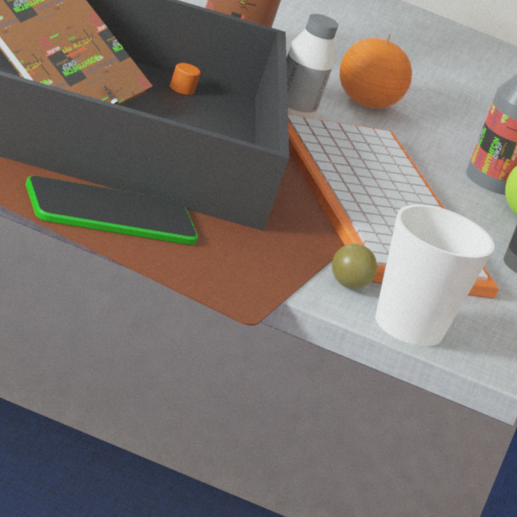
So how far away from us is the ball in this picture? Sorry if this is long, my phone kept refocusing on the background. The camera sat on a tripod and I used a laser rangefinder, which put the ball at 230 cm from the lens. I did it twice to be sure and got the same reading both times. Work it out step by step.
Depth ≈ 230.0 cm (from the question)
No estimate is needed, so the answer is 230.0 cm.
